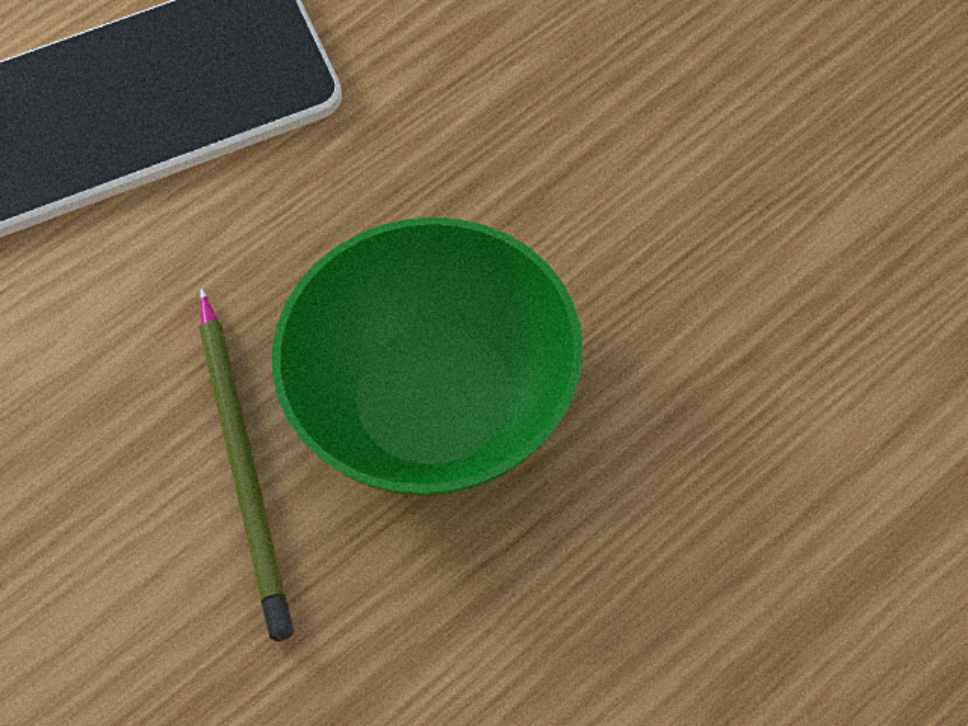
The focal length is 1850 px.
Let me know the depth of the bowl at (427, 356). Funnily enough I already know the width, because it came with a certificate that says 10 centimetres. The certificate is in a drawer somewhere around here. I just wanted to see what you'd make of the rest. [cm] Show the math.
True span ≈ 10.0 cm (given)
Edge pixels: (273, 356), (581, 356)
Span in the image = 581 - 273 = 308 px
Distance from the camera = focal length × true span / span in the image = 1850 × 10.0 / 308 = 60.1 cm
